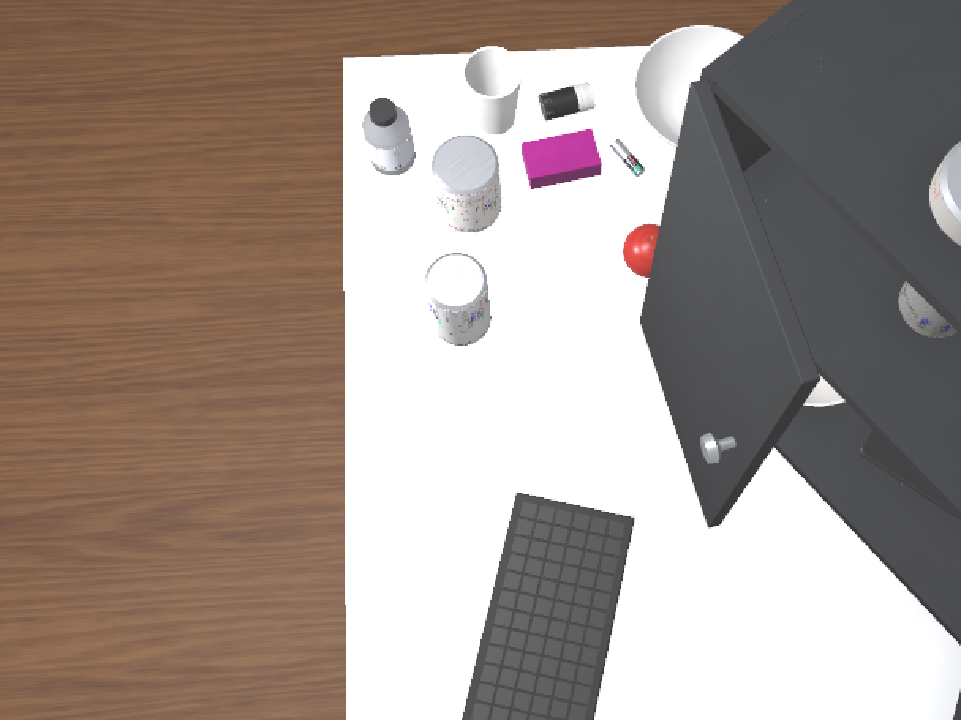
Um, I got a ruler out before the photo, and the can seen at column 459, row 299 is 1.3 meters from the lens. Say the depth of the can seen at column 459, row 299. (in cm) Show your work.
Distance ≈ 130.0 cm (your figure)
Answer: 130.0 cm
